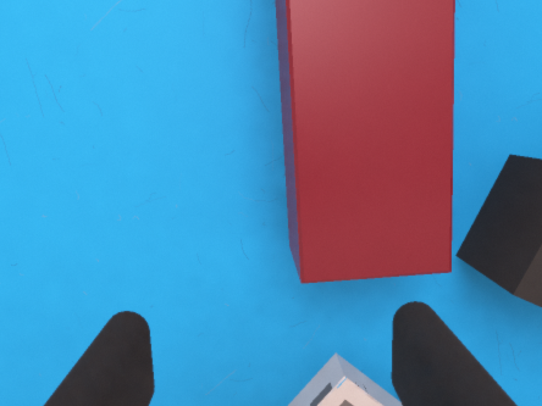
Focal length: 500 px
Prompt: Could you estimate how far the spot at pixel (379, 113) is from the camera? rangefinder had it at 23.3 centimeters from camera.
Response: 23.3 centimeters

